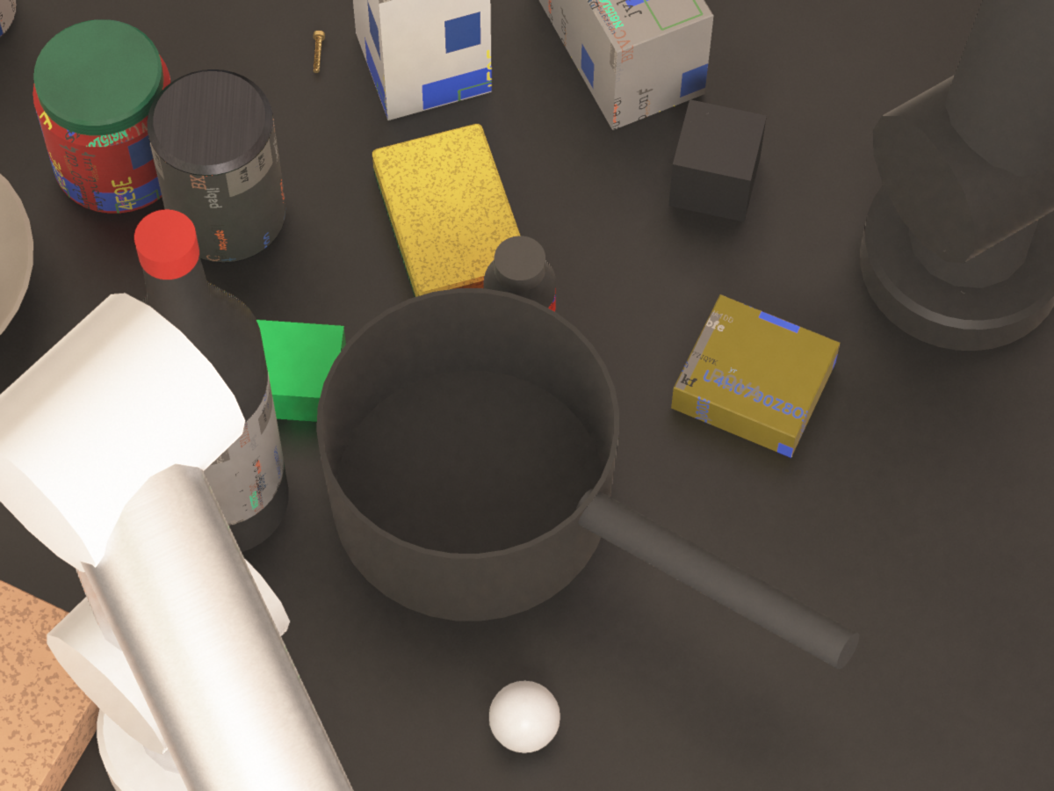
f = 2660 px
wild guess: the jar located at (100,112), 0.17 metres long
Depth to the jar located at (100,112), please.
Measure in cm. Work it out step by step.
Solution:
Physical size ≈ 12.1 cm
Endpoints: (91, 209), (107, 19)
Size in the image = √((107 − 91)² + (209 − 19)²) = 191 px
Distance from the camera = focal length × physical size ÷ size in the image = 2660 × 12.1 ÷ 191 = 168.5 cm
